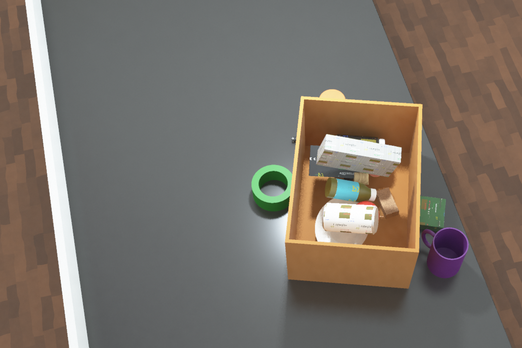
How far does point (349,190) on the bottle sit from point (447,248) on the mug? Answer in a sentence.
It's about 32 cm.

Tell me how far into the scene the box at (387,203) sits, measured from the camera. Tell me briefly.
199 cm from the camera.

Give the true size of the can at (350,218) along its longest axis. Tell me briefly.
Roughly 13 cm at its longest.

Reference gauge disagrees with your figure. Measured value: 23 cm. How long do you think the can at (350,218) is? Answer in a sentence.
It's 23 cm long.

